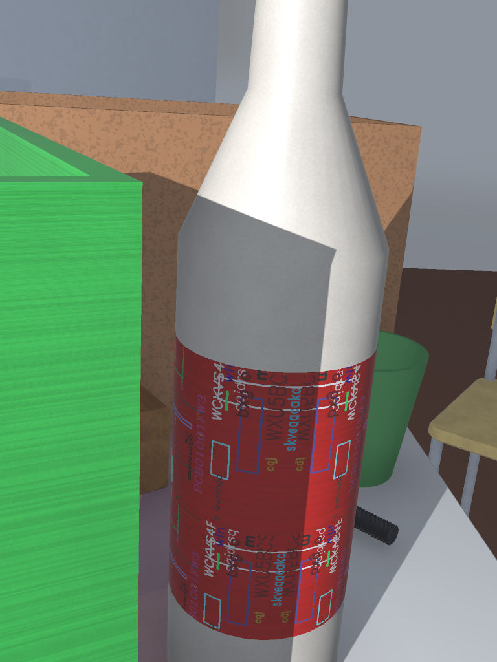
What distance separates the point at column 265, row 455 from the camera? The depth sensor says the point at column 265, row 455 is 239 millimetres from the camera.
239 millimetres
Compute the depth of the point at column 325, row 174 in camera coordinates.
221 millimetres
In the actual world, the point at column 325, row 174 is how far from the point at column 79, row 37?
4670 millimetres
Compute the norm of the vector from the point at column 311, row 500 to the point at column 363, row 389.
43 millimetres
